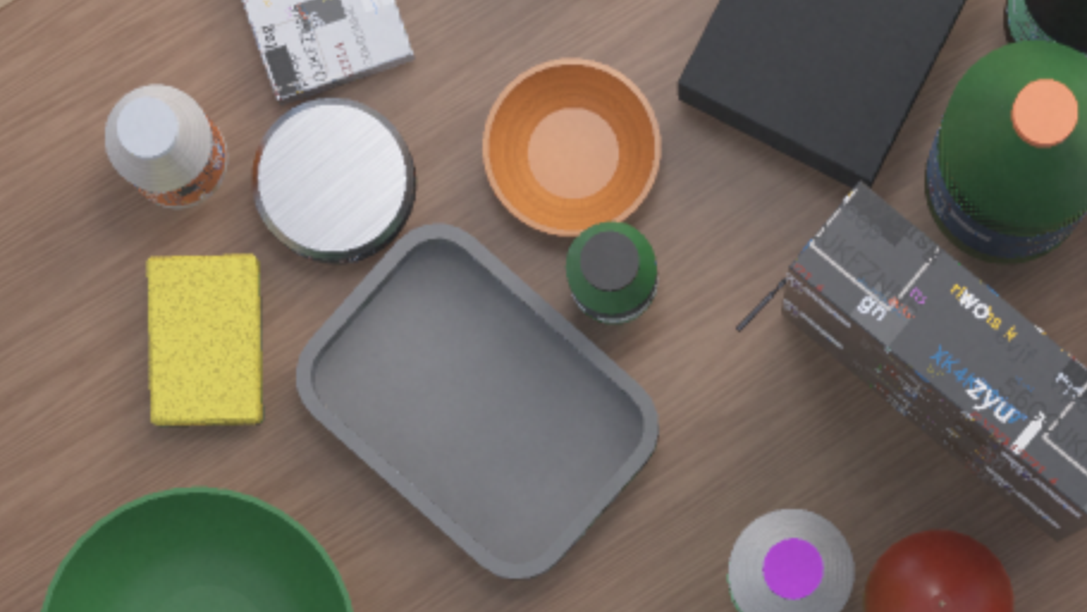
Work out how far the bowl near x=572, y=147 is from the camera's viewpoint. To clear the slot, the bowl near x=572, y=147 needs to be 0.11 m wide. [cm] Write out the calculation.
True size ≈ 9.1 cm
Endpoints: (489, 173), (652, 118)
Size in pixels = √((652 − 489)² + (173 − 118)²) = 172 px
Focal length ≈ 4970 px
Depth = focal length × true size ÷ size in pixels = 4970 × 9.1 ÷ 172 = 262.9 cm
